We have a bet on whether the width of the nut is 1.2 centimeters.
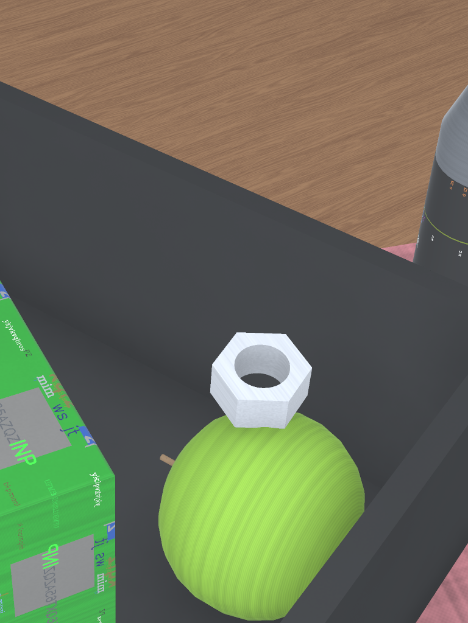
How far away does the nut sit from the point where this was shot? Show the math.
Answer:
Actual size ≈ 3.6 cm
Edge pixels: (211, 378), (309, 382)
Apparent size = sqrt((309 - 211)^2 + (382 - 378)^2) = 98 px
Focal length ≈ 1240 px
Distance from the camera = focal length * actual size / apparent size = 1240 * 3.6 / 98 = 45.6 cm
